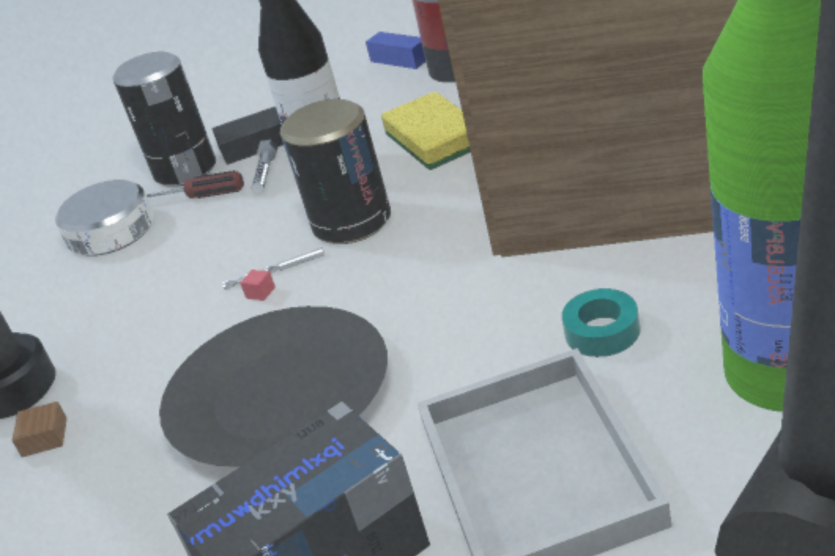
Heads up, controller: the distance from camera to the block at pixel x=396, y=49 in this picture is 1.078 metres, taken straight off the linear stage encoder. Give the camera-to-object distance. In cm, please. 107.8 centimetres.
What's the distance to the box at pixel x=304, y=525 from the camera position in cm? The depth is 53.5 centimetres.
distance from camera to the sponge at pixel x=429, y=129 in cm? It's 93.2 centimetres away.
